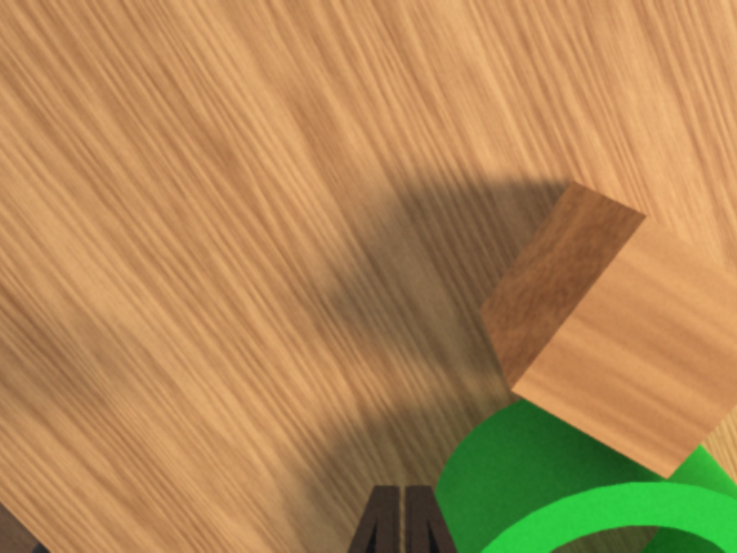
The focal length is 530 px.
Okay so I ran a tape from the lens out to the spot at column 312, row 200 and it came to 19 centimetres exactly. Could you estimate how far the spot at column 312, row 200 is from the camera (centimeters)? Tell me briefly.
It's 19 centimetres away.
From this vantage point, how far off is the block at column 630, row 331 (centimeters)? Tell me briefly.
13.8 centimetres.
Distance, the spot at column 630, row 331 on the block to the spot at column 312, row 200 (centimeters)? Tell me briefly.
It comes to 11.2 centimetres.
